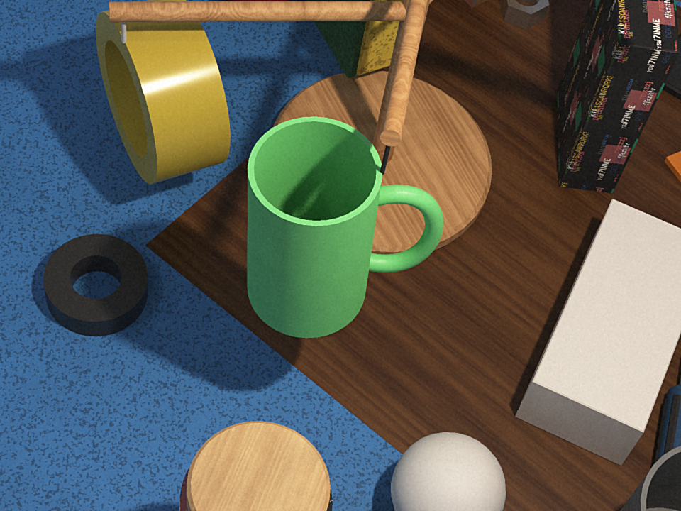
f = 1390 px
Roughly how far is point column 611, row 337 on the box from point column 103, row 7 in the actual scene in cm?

44 centimeters

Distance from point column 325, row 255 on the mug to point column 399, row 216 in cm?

24 centimeters

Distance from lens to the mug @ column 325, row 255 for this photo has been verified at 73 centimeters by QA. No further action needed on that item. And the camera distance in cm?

73 centimeters

